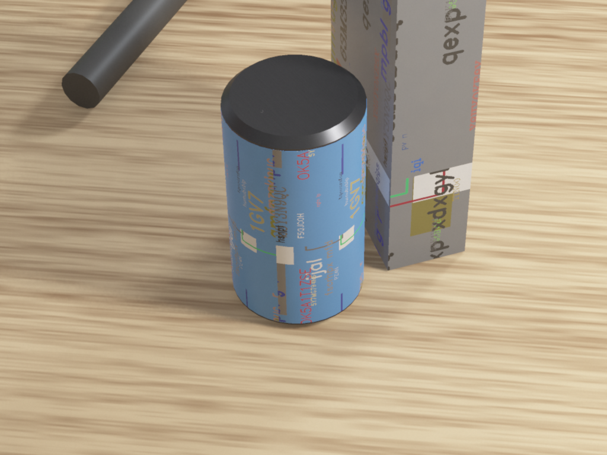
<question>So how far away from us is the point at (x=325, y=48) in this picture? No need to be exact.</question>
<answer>I'd estimate 90 cm.</answer>
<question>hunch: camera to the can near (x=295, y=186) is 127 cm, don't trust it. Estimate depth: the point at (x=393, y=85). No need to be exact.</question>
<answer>Around 68 cm.</answer>
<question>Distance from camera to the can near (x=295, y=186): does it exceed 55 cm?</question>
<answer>Yes.</answer>
